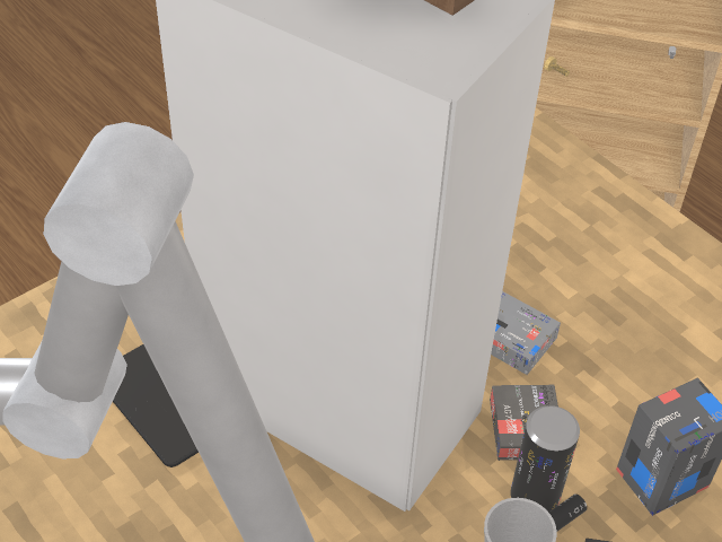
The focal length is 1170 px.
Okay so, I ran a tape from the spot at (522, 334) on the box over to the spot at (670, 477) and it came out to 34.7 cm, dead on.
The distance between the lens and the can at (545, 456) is 157.2 cm.
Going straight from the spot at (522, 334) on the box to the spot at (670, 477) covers 34.7 cm.
